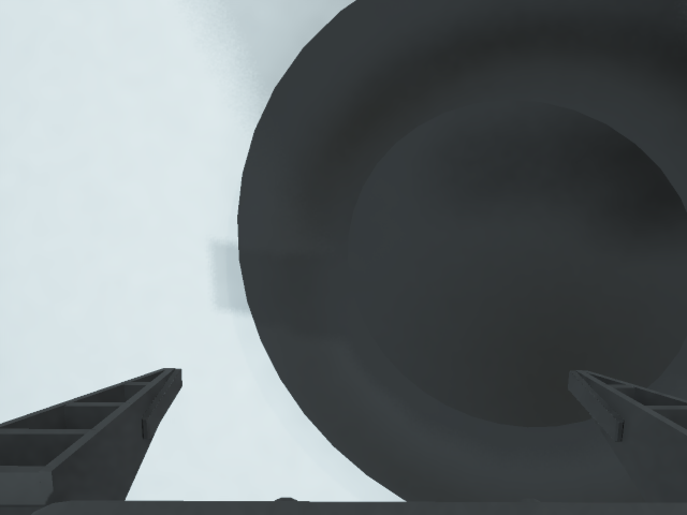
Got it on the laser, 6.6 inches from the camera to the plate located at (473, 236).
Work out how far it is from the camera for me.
6.6 inches

